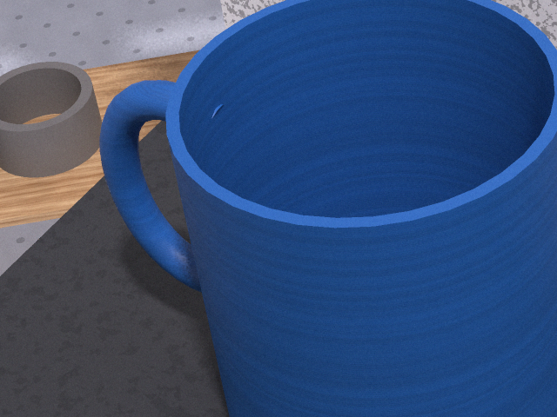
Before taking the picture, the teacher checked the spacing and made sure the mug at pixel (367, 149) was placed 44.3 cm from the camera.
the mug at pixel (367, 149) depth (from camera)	44.3 cm
